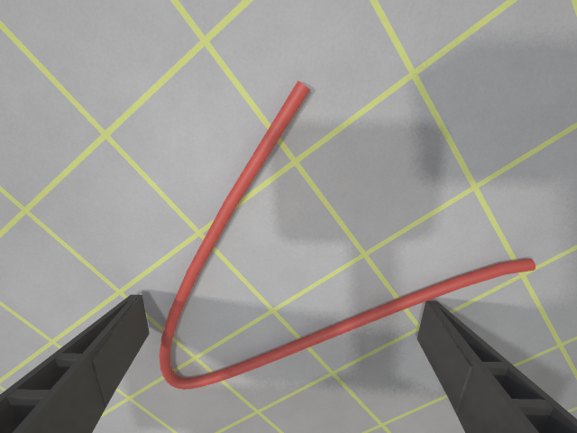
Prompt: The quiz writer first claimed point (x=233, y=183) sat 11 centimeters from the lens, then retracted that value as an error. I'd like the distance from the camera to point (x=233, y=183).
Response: 9.5 centimeters

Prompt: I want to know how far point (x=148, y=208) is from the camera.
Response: 9.8 centimeters

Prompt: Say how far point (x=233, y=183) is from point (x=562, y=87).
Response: 9.8 centimeters

